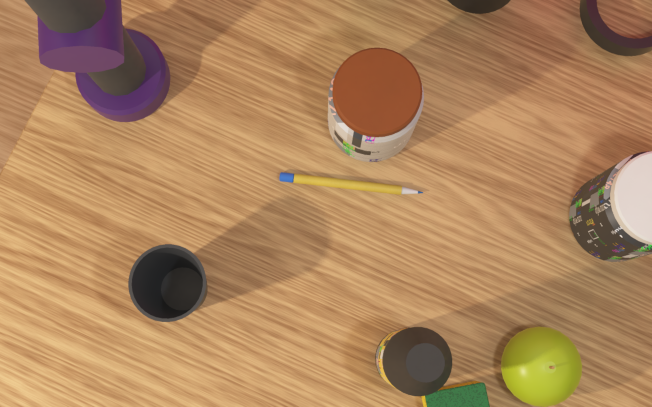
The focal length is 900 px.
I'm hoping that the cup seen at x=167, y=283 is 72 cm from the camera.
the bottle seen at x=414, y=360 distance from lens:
69.2 cm
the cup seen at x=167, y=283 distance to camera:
86.9 cm
